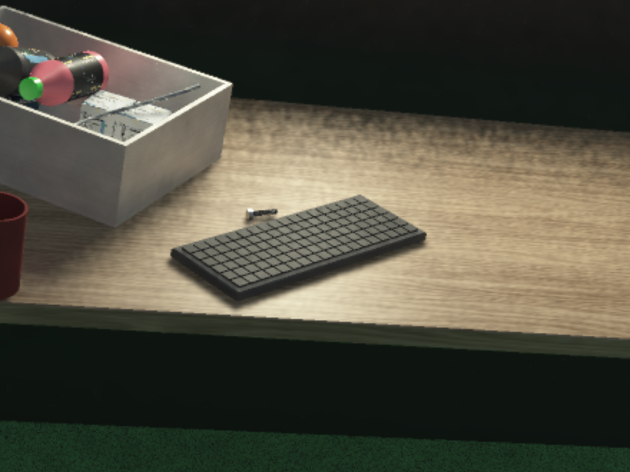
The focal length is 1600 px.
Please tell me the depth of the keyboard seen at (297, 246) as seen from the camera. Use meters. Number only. 2.11
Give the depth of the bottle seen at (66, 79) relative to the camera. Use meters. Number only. 2.18
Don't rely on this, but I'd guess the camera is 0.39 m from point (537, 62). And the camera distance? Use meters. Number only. 2.84
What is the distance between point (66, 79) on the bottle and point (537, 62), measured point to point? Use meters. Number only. 0.99
